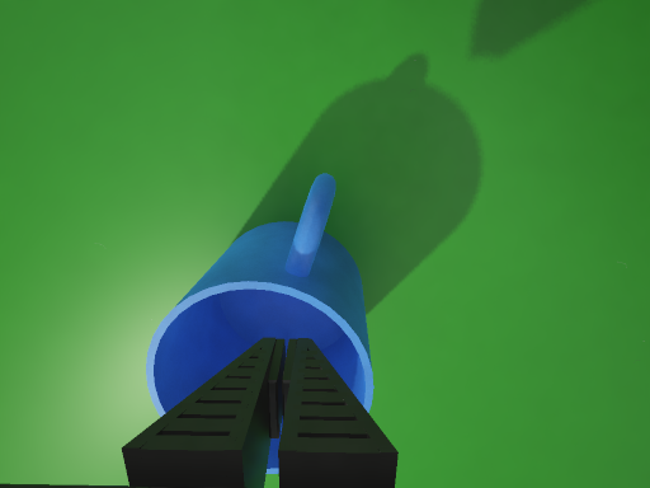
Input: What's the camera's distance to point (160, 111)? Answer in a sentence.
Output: The depth of point (160, 111) is 199 mm.
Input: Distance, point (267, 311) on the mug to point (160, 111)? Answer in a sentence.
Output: From point (267, 311) on the mug to point (160, 111) it is 126 mm.
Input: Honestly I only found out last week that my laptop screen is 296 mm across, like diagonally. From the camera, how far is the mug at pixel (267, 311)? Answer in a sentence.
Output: Measured from the camera, the mug at pixel (267, 311) is 228 mm away.
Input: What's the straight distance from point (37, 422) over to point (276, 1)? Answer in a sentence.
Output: From point (37, 422) to point (276, 1) it is 316 mm.
